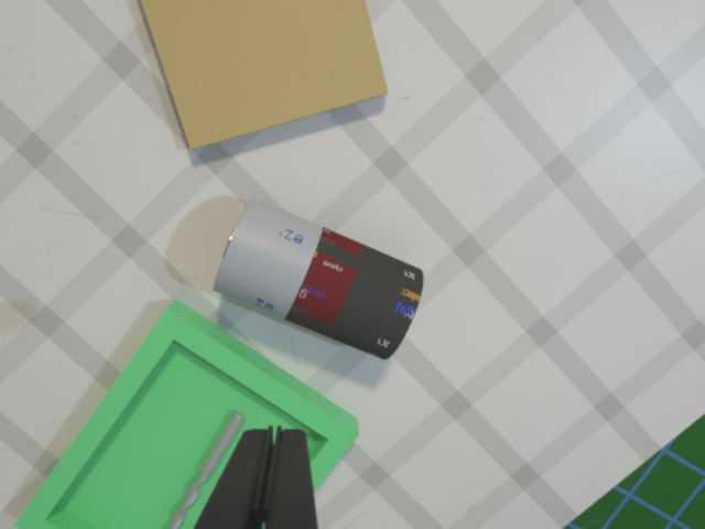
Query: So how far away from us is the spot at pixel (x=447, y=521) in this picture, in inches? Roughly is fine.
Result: 9 inches
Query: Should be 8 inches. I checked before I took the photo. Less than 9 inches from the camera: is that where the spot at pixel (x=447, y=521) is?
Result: yes
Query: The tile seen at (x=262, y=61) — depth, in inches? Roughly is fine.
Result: 6 inches
